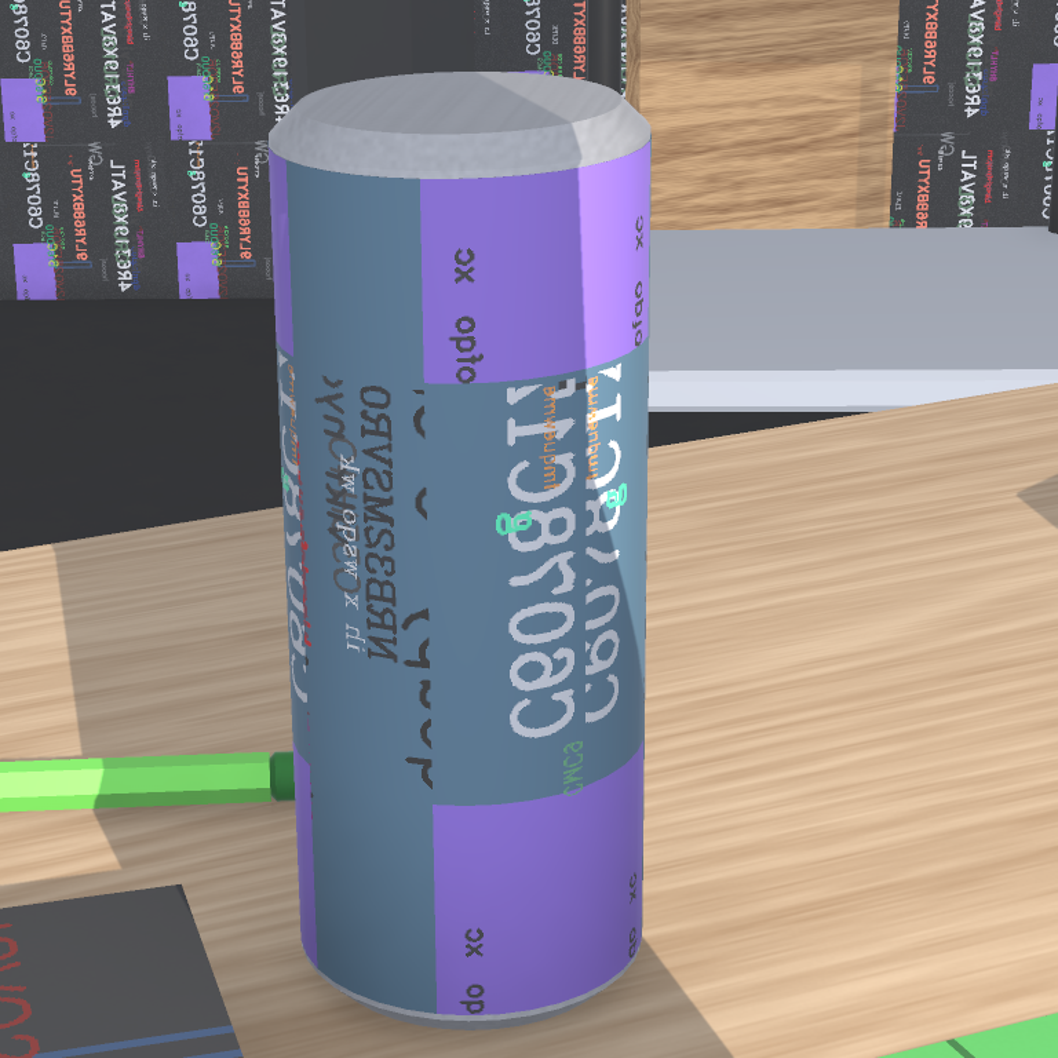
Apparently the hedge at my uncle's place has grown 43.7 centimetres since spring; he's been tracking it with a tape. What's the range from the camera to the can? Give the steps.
Physical size ≈ 5.1 cm
Opposite edges: (285, 551), (645, 551)
Size in pixels = 645 - 285 = 360 px
Focal length ≈ 2550 px
Depth = focal length × physical size / size in pixels = 2550 × 5.1 / 360 = 36.1 cm
